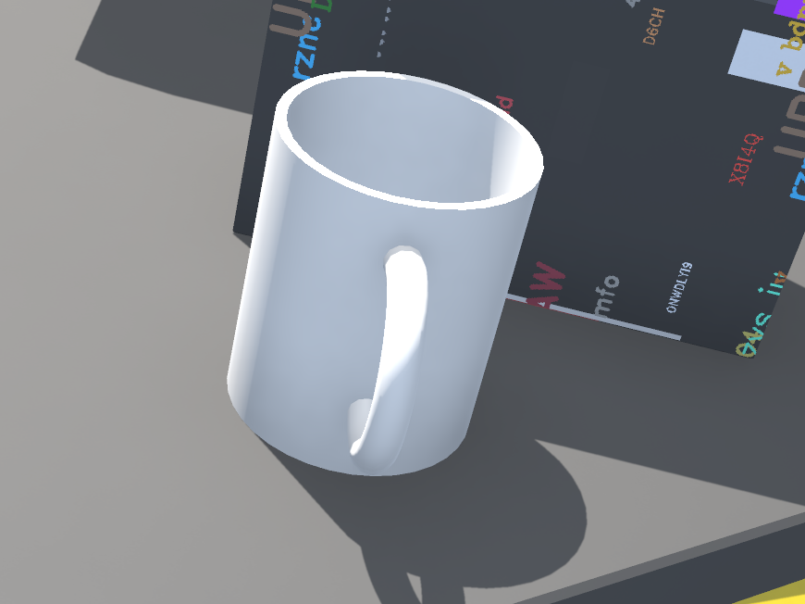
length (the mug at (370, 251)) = 109 mm
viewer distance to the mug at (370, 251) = 413 mm
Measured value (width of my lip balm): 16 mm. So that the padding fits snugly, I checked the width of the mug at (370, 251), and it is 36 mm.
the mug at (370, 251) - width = 36 mm
